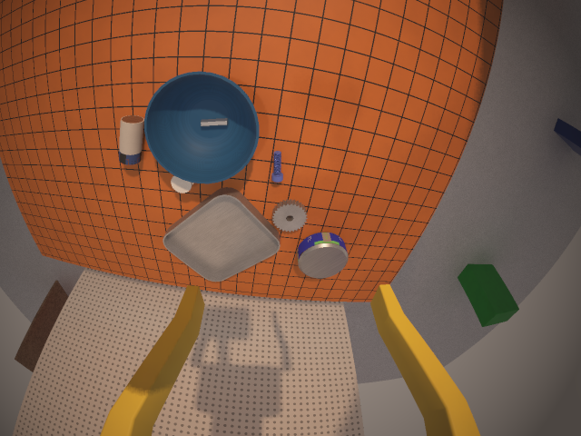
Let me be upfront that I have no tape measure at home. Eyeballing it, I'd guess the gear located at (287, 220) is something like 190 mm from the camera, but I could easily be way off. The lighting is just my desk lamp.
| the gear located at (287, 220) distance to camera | 382 mm |
